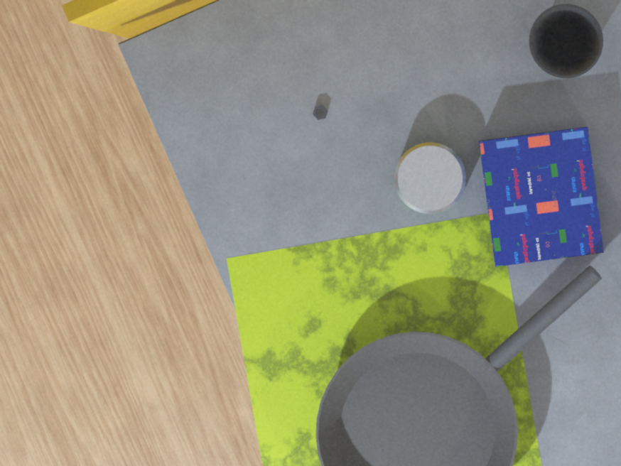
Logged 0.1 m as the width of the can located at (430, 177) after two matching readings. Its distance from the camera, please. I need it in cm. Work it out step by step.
True size = 10.0 cm (given)
Edges: (394, 177), (465, 177)
Size in the image = 465 - 394 = 71 px
Focal length: about 4110 px
Distance from the camera = focal length * true size / size in the image = 4110 * 10.0 / 71 = 578.9 cm
